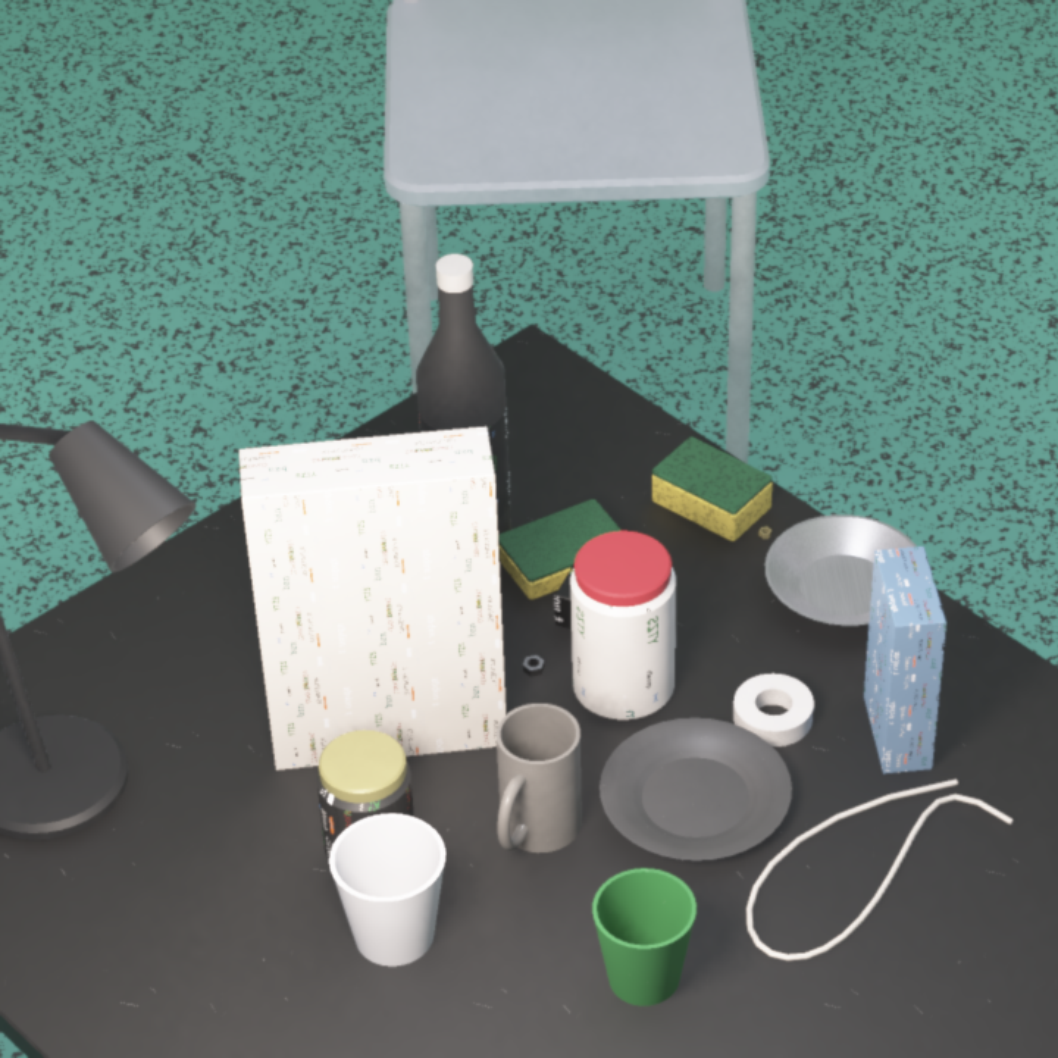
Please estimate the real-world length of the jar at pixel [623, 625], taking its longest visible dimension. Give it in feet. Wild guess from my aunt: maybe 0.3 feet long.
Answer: About 0.5 feet.
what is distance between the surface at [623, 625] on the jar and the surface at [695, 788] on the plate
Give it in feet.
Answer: About 0.5 feet.
